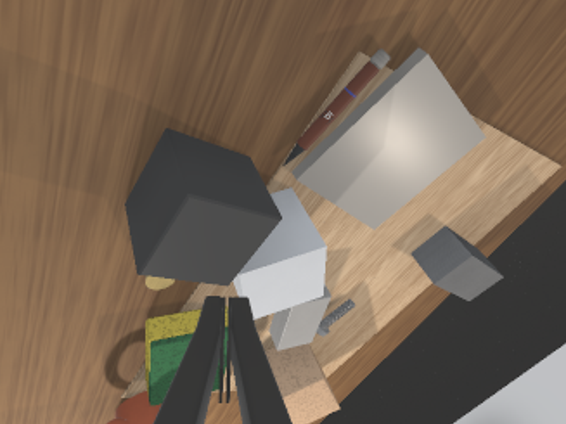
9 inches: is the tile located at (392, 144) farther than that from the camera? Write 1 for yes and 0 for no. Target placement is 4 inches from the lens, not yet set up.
1

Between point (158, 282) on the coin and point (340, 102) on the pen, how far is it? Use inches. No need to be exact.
7

